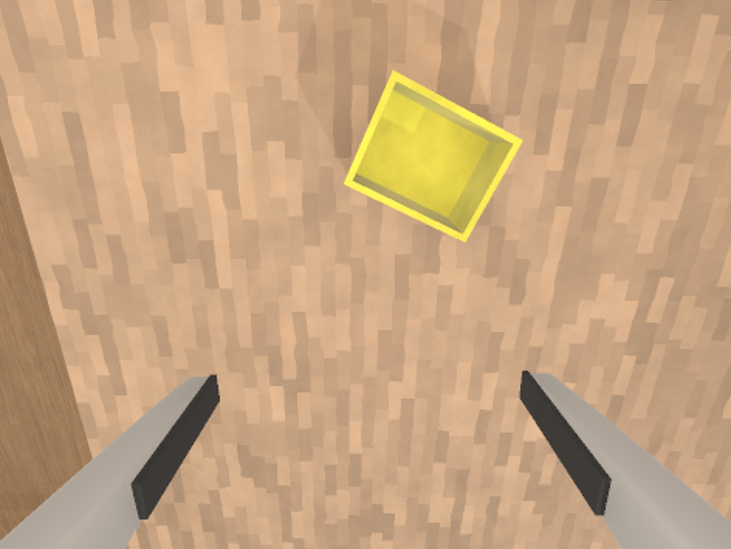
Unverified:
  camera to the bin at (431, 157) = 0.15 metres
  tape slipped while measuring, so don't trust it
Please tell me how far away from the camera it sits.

0.39 metres

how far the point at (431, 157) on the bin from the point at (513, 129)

0.07 metres

